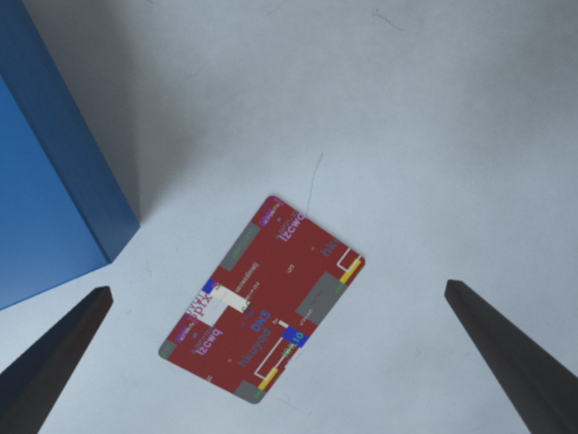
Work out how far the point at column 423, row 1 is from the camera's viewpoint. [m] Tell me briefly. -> I'd estimate 0.144 m.
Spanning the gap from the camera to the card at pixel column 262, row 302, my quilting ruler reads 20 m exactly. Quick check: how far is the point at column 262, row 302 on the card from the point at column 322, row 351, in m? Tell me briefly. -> Somewhere around 0.039 m.
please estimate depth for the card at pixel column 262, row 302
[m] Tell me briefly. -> That 20 m doesn't fit this picture. I'd estimate 0.161 m.
